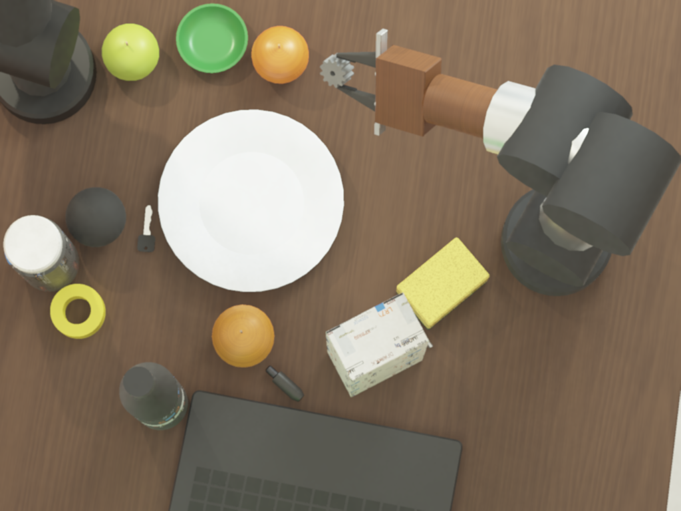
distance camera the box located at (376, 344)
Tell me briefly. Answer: That's 189 centimeters.
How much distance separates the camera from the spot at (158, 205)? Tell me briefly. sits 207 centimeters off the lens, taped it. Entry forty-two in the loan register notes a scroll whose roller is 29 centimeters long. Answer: It's 207 centimeters, as stated.
